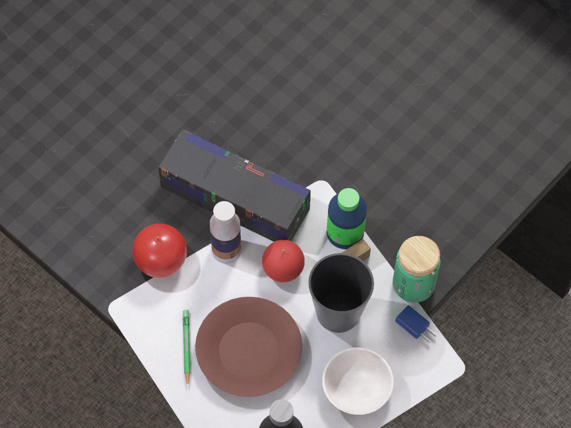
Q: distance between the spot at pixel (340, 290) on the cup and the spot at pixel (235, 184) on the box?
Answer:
0.22 meters
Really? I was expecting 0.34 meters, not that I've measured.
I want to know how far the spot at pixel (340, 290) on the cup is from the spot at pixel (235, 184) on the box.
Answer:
0.22 meters or so.
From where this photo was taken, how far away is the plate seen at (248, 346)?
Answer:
The depth is 2.29 meters.
